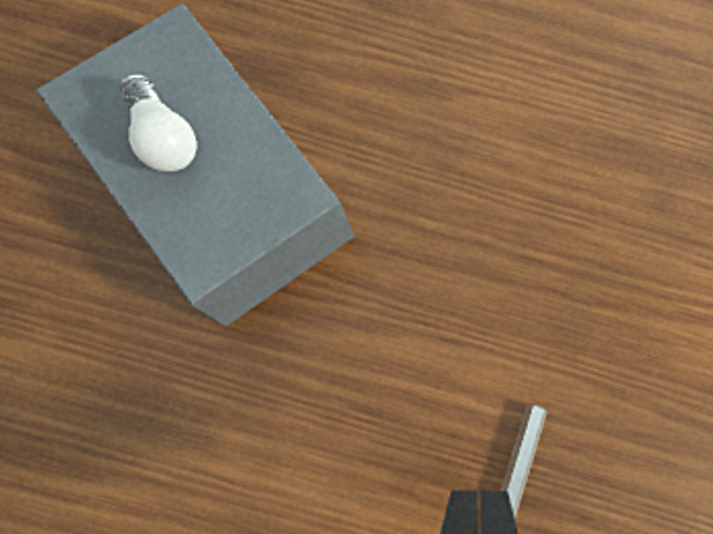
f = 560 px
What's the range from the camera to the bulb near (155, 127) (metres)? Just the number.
0.23
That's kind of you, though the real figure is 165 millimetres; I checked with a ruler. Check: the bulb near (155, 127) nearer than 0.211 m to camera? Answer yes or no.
yes
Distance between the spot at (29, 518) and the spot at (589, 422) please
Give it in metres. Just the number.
0.169
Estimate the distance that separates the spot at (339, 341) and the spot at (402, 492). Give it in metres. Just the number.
0.051
